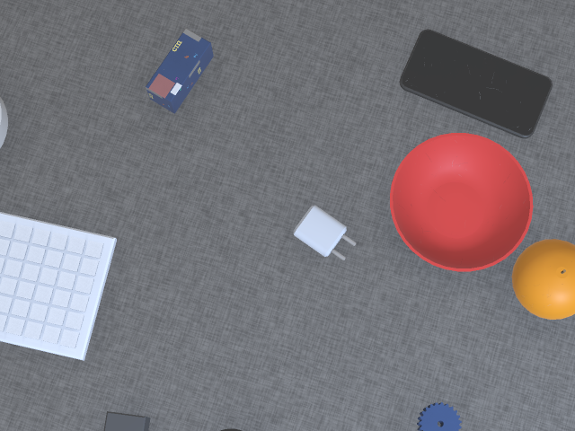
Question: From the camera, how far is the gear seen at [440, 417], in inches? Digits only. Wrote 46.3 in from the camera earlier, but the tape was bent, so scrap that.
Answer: 42.1

